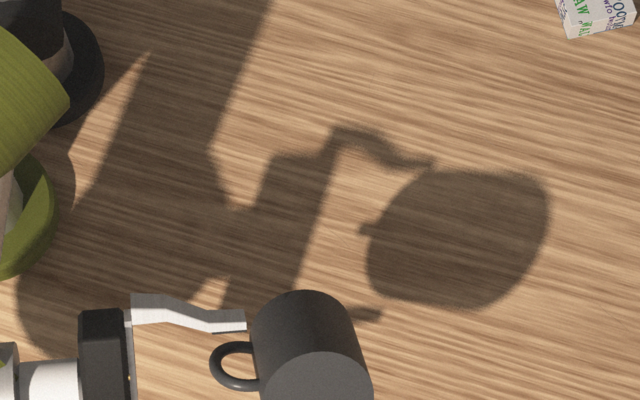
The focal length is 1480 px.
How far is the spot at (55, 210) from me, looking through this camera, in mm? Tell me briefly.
Looks like 1417 millimetres.
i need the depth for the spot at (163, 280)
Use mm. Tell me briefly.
It's 1413 millimetres away.
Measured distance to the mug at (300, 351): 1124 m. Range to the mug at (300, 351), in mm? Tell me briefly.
1124 m can't be right. It looks like about 1124 millimetres.
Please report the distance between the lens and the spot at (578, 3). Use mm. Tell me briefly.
1482 millimetres, roughly.
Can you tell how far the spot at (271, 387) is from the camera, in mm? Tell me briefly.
It's roughly 1128 millimetres from the lens.
